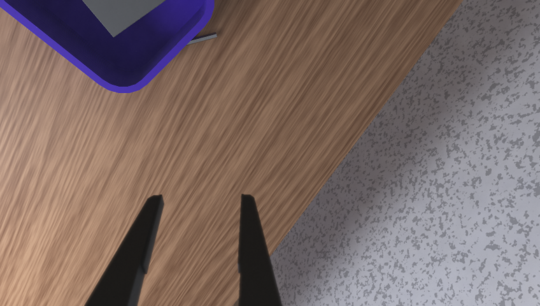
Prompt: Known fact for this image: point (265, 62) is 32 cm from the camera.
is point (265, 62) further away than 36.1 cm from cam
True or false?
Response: false

